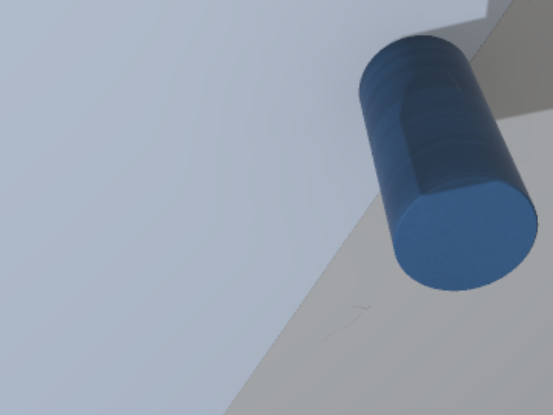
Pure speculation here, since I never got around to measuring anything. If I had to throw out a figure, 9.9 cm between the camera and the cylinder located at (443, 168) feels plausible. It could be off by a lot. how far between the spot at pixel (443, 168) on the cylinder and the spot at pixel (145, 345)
10.1 cm
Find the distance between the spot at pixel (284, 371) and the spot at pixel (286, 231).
4.2 cm
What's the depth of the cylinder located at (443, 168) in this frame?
12.7 cm
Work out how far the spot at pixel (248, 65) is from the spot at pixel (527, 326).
9.3 cm
